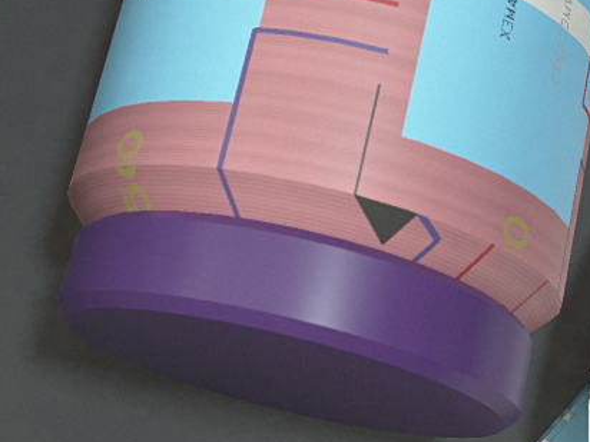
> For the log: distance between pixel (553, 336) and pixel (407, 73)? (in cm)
9 centimeters
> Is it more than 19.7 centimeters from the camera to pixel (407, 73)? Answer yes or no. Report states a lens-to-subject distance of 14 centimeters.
No
